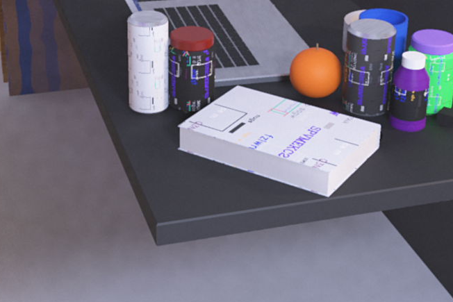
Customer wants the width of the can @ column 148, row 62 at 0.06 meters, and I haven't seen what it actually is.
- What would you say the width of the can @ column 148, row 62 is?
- Approximately 0.05 meters
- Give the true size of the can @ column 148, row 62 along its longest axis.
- Approximately 0.14 meters
